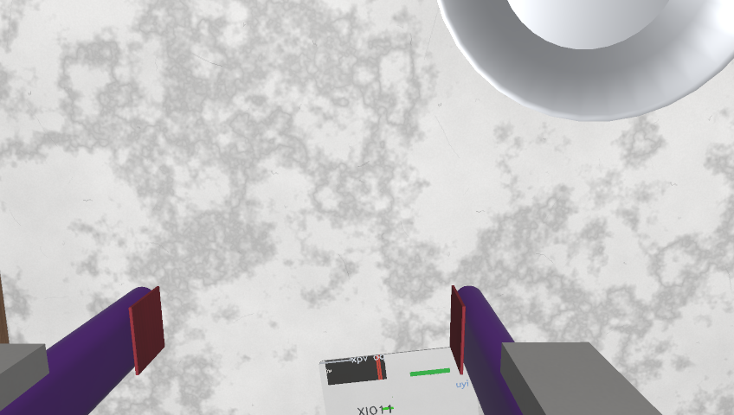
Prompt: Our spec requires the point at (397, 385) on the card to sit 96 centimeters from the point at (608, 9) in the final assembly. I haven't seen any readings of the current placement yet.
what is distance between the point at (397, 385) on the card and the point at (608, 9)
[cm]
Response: 21.9 centimeters

